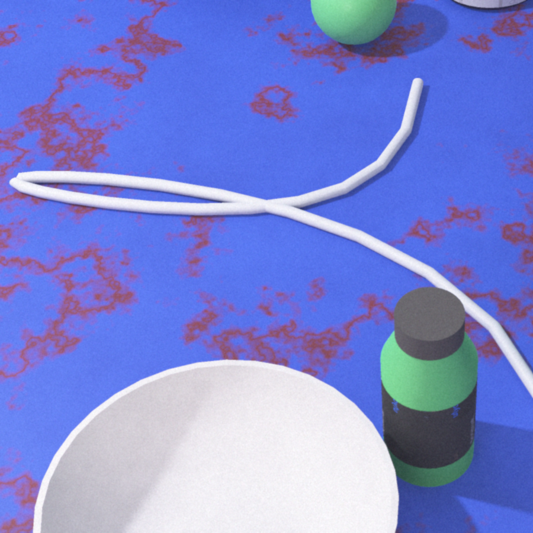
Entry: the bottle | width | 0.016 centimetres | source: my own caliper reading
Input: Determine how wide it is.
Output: That 0.016 centimetres doesn't fit this picture. I'd estimate 4.1 centimetres.
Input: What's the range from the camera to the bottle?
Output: 57.4 centimetres
